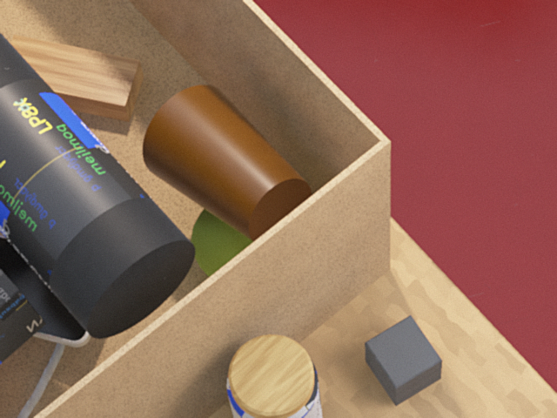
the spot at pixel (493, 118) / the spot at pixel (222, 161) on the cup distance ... 102.6 centimeters
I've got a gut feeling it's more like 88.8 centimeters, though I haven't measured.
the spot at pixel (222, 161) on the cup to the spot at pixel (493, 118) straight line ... 102.6 centimeters
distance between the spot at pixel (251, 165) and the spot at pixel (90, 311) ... 18.3 centimeters
